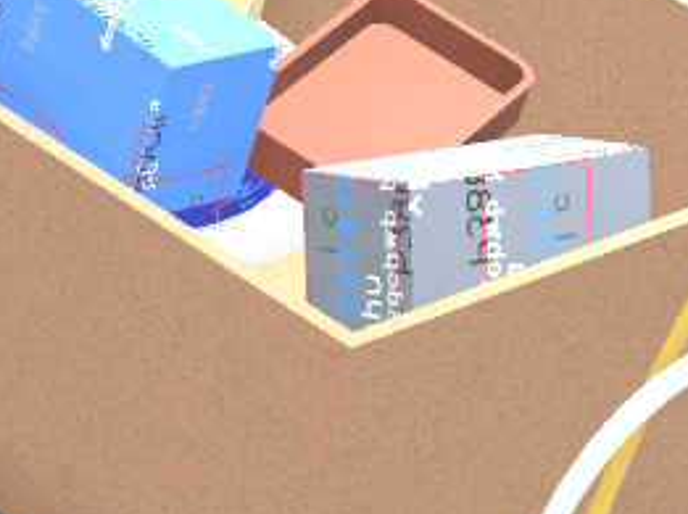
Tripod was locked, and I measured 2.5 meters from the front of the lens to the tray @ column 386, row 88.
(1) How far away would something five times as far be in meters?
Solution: 12.5 meters
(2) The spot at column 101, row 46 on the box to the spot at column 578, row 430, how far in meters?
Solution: ~0.24 meters
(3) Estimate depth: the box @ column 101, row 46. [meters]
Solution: ~2.38 meters
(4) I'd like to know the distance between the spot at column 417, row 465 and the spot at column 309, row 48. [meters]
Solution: ~0.26 meters
